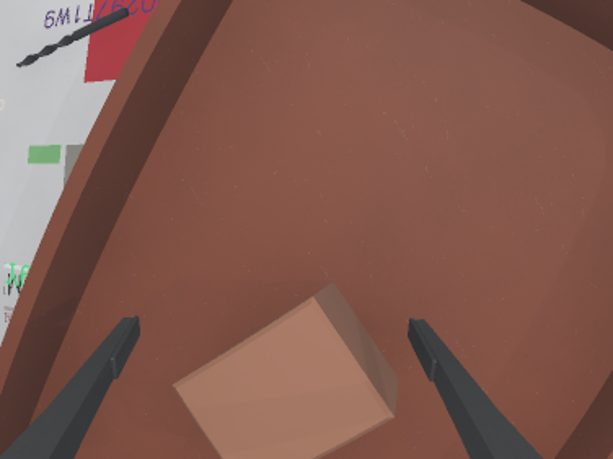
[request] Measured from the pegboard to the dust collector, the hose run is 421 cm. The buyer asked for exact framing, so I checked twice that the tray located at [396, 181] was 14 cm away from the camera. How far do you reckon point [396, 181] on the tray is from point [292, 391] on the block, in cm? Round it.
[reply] About 6 cm
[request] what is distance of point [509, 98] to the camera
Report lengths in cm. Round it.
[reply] About 13 cm
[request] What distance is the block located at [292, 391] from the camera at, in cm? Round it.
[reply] About 11 cm
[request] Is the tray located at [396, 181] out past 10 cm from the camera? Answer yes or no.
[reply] Yes
